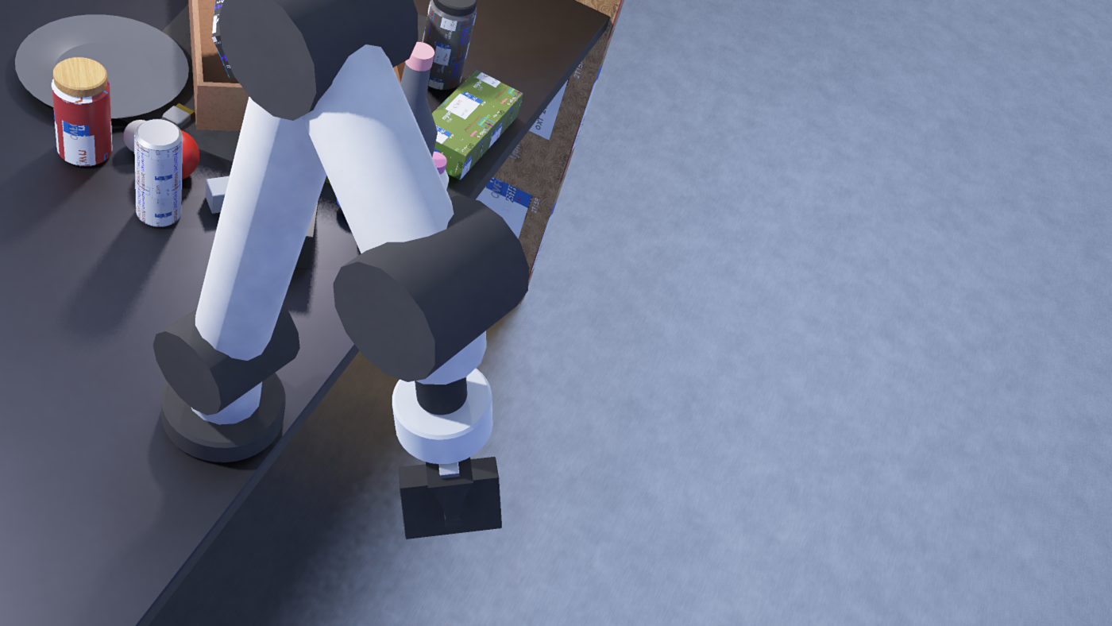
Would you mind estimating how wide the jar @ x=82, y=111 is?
6 cm
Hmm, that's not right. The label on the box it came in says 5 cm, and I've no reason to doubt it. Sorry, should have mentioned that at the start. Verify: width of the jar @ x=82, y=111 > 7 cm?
no
